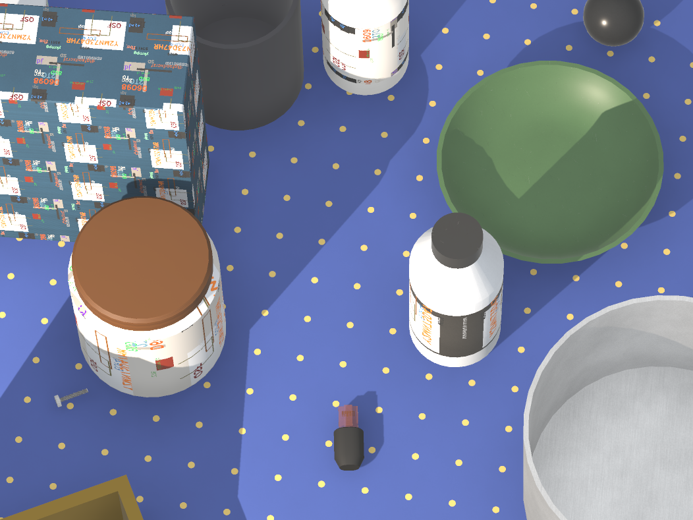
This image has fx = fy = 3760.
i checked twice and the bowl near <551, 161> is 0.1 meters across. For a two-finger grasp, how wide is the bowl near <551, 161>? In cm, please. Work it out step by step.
Actual size ≈ 10.0 cm (your figure)
Answer: 10.0 cm
